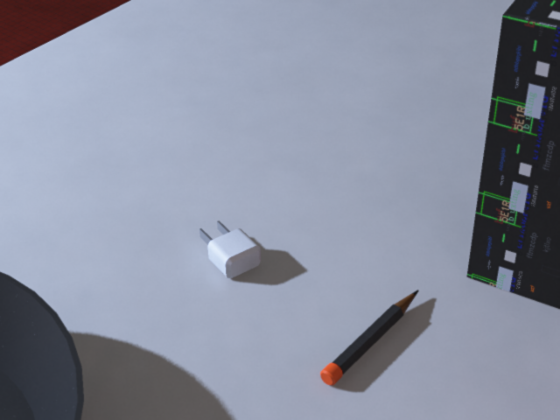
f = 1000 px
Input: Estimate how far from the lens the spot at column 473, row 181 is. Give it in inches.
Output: 26 inches
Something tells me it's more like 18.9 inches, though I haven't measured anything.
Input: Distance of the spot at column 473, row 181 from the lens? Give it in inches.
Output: 26 inches
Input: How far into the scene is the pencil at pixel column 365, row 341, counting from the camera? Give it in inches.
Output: 21.1 inches
